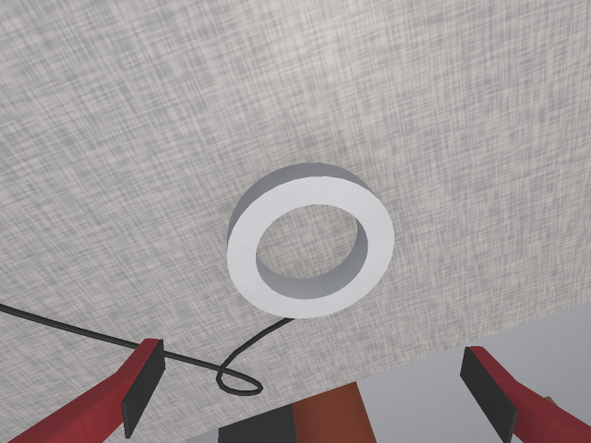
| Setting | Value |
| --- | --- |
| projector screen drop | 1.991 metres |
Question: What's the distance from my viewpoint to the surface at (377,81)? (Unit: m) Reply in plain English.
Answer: The range from the camera to the surface at (377,81) is 0.211 metres.

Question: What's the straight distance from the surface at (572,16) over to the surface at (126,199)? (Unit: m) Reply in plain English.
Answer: The segment joining the surface at (572,16) and the surface at (126,199) has a length of 0.291 metres.

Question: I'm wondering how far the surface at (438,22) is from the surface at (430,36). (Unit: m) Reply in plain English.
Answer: Measured point to point, the surface at (430,36) and the surface at (438,22) are 0.008 metres apart.

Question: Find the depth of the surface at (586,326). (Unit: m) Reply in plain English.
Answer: The depth of the surface at (586,326) is 1.545 metres.

